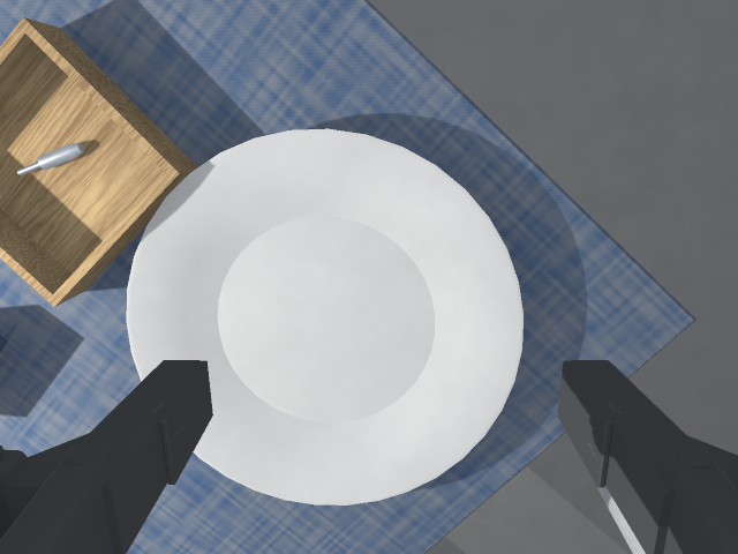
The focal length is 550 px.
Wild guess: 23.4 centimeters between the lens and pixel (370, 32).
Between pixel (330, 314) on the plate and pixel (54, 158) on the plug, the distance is 19.9 centimeters.
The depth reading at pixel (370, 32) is 32.7 centimeters.
